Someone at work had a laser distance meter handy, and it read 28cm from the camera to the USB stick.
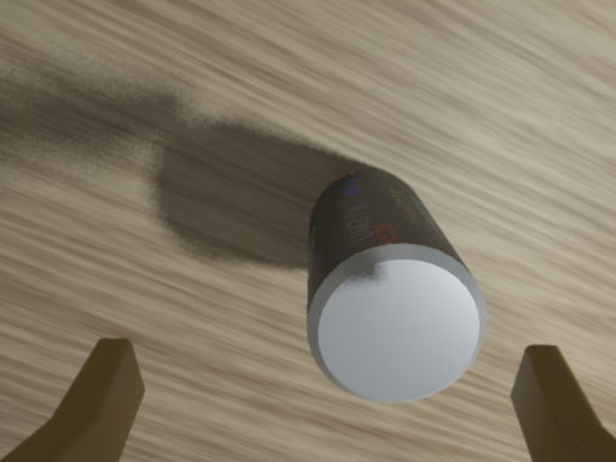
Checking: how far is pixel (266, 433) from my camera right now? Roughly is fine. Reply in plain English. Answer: Pixel (266, 433) is at a depth of 35cm.
